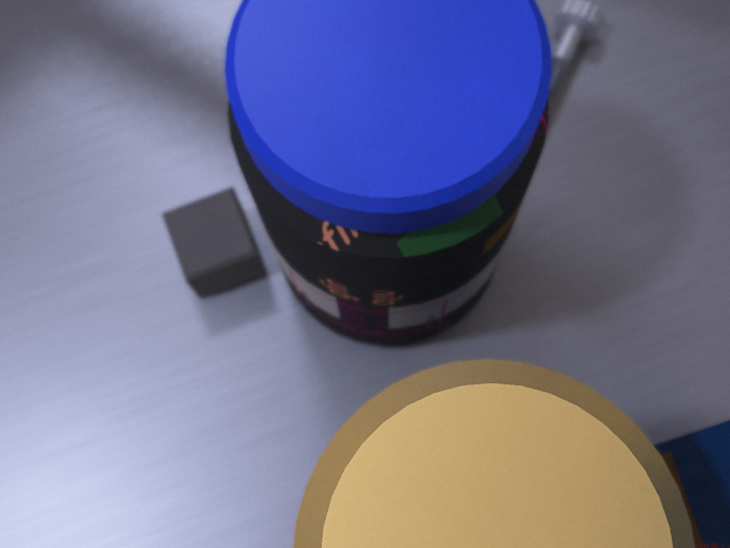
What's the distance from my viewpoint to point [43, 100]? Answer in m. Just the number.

0.285

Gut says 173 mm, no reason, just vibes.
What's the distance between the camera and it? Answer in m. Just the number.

0.285

